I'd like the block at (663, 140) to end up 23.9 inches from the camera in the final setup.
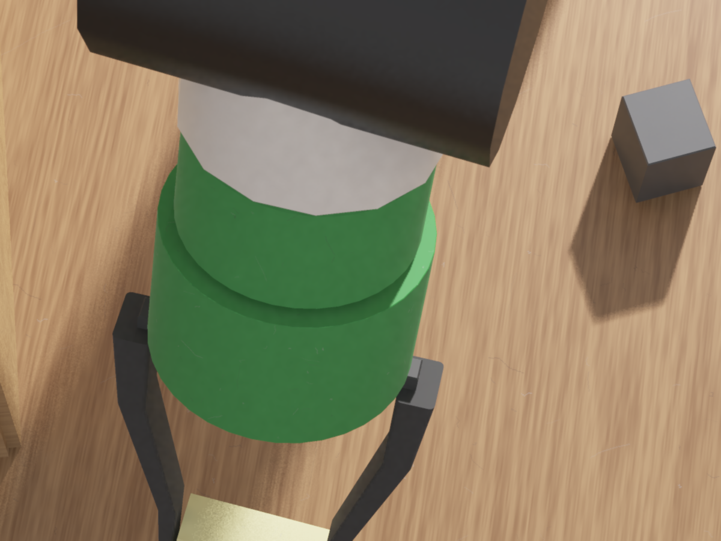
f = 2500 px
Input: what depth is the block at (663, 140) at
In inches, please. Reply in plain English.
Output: The depth is 38.2 inches.
